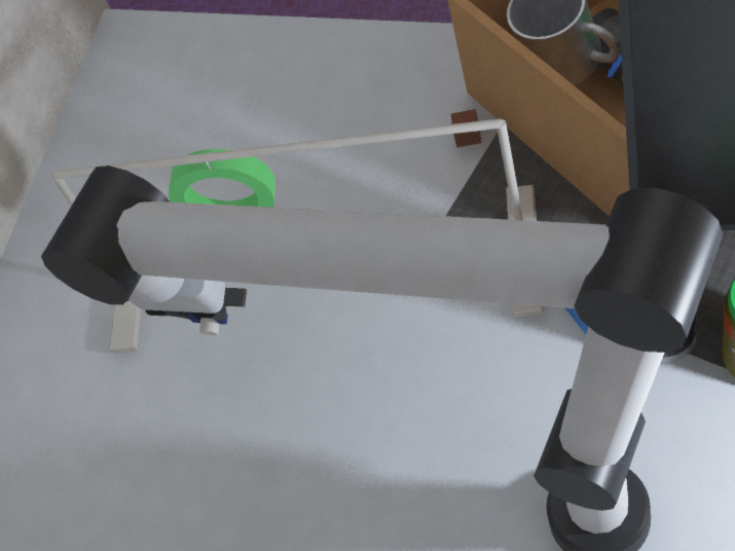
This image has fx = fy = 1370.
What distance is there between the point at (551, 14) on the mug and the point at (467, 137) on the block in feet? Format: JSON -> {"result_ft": 0.5}
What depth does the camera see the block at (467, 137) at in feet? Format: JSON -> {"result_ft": 5.1}
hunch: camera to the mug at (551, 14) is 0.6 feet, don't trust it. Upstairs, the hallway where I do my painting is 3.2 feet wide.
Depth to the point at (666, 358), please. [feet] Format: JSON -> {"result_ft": 4.5}
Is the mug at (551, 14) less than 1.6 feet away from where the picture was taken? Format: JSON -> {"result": false}
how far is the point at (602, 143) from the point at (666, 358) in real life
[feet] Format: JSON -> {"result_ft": 0.7}
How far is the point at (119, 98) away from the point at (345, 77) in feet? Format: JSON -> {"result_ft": 1}
